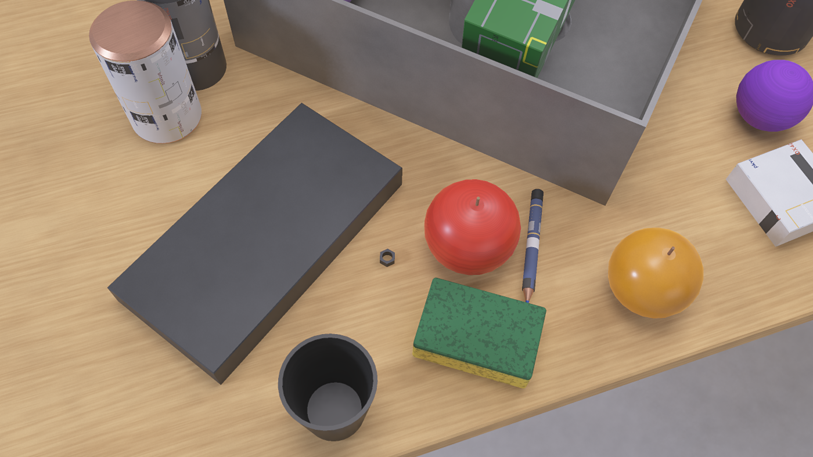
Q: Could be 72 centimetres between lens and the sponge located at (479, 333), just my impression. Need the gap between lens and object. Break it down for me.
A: Real span ≈ 9.5 cm
Endpoints: (421, 315), (538, 349)
Span in the image = √((538 - 421)² + (349 - 315)²) = 122 px
Focal length ≈ 740 px
Depth = focal length × real span / span in the image = 740 × 9.5 / 122 = 57.6 cm
